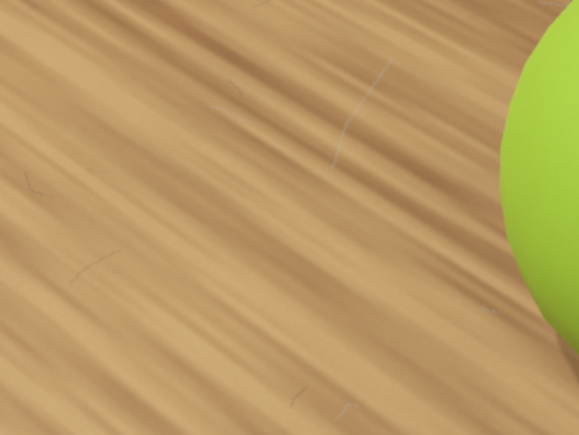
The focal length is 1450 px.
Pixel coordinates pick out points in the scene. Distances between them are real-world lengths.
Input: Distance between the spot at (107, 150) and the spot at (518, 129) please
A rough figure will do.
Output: about 0.11 m
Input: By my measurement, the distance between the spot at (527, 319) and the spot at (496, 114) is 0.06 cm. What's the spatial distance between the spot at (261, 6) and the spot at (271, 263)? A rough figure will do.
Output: about 0.08 m
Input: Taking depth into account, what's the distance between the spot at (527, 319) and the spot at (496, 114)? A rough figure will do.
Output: 0.06 cm can't be right. It looks like about 0.06 m.
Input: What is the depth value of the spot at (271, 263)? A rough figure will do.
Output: about 0.29 m
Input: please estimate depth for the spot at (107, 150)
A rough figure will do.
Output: about 0.31 m
